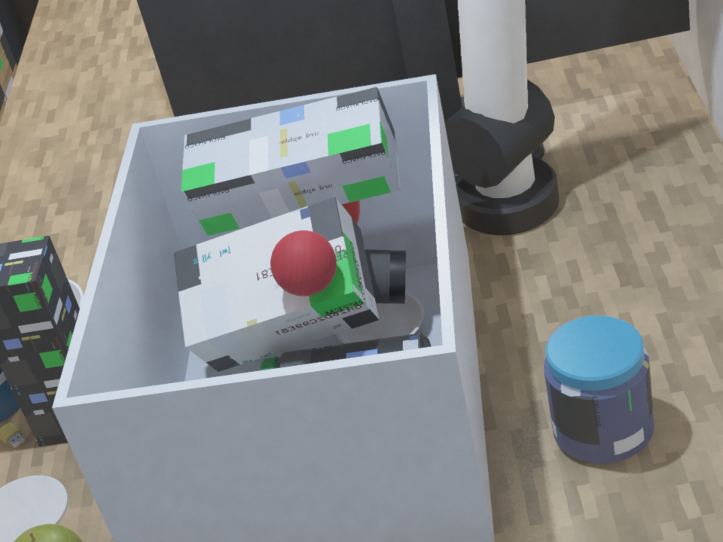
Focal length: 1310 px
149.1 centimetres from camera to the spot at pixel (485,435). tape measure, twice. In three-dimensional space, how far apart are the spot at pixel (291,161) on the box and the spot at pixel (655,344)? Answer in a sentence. Measured point to point, the spot at pixel (291,161) on the box and the spot at pixel (655,344) are 48.2 centimetres apart.
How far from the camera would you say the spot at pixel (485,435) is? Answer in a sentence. In camera coordinates, the spot at pixel (485,435) has a depth of 149.1 centimetres.
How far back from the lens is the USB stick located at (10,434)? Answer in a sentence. In camera coordinates, the USB stick located at (10,434) has a depth of 163.2 centimetres.
